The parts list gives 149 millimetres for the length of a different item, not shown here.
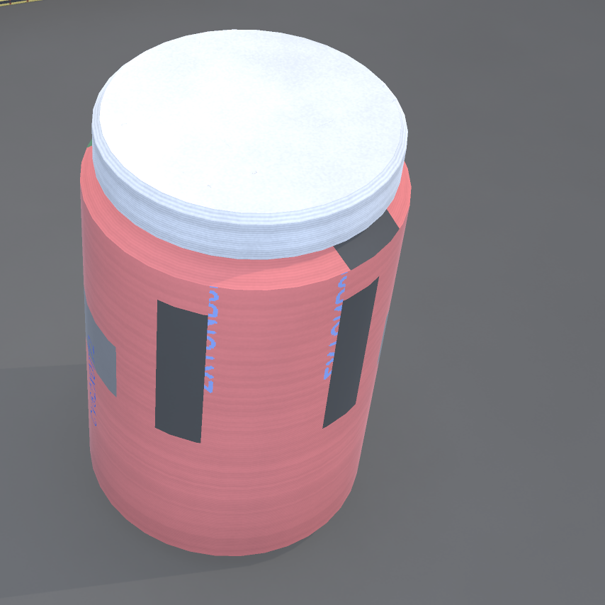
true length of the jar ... 155 millimetres
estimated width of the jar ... 84 millimetres
